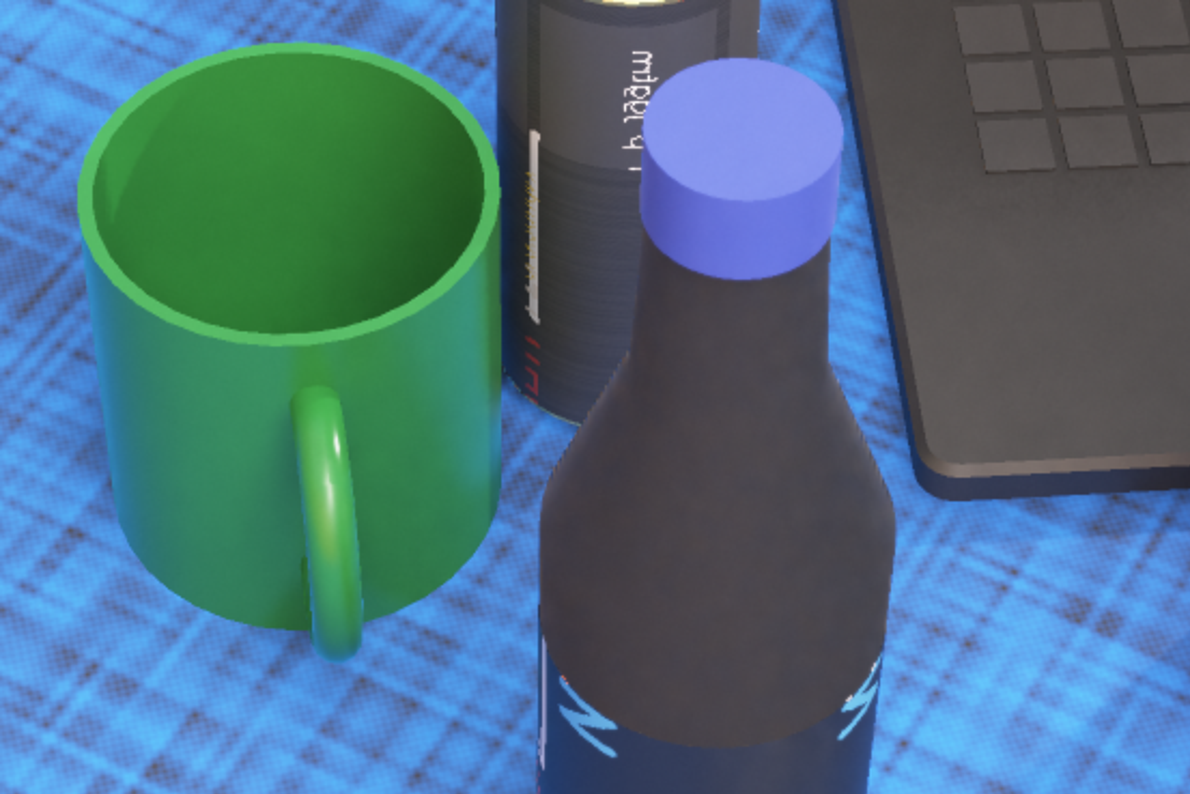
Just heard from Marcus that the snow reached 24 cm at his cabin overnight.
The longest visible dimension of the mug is 12 cm.
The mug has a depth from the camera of 83 cm.
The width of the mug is 8 cm.
